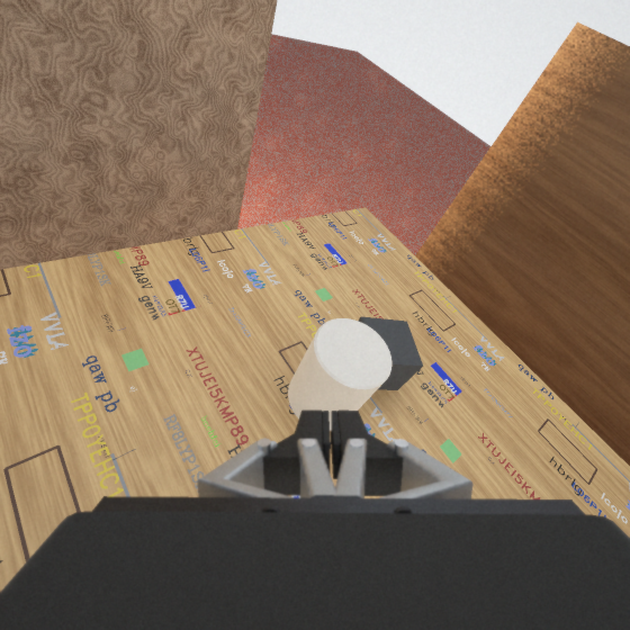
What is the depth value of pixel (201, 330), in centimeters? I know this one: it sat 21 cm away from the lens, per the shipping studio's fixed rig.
21 cm

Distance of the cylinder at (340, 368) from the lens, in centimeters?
~15.8 cm

